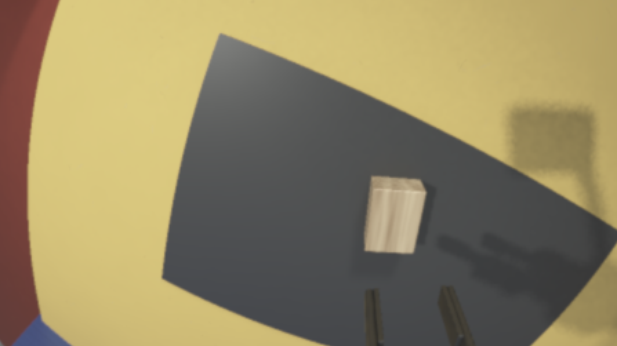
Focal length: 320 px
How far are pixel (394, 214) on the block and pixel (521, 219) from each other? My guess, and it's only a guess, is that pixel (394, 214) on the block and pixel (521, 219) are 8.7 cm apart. 10.8 cm
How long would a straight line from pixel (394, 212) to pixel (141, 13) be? 21.9 cm
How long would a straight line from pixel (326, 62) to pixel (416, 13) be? 6.2 cm
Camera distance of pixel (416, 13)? 16.4 cm
